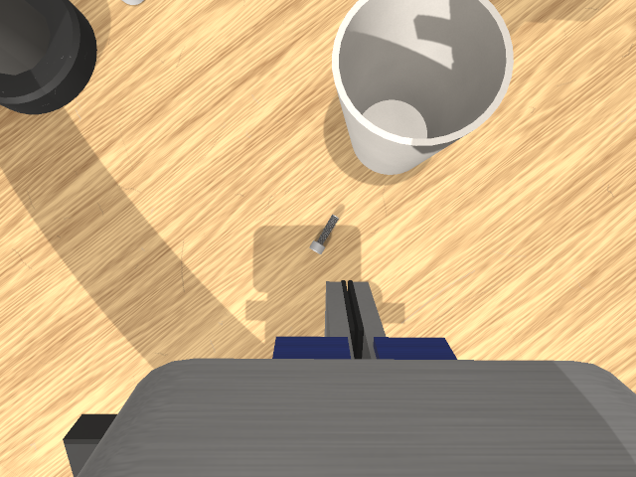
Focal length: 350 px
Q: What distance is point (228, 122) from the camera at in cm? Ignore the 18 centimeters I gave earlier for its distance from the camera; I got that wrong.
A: 25 centimeters
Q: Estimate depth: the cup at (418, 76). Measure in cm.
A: 21 centimeters
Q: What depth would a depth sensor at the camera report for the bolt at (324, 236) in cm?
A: 23 centimeters
